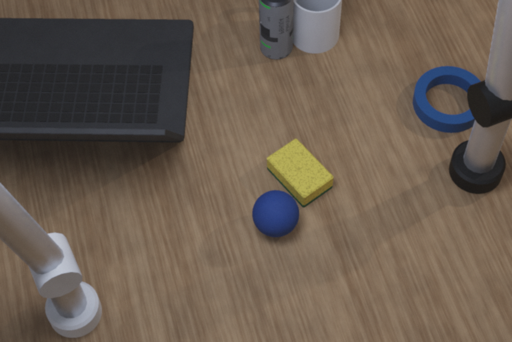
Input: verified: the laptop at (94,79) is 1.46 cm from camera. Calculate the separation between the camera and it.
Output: It looks closer to 1.46 m, so I'd double-check that 1.46 cm.
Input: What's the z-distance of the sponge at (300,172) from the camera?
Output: 1.34 m
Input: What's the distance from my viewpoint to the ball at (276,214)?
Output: 1.27 m
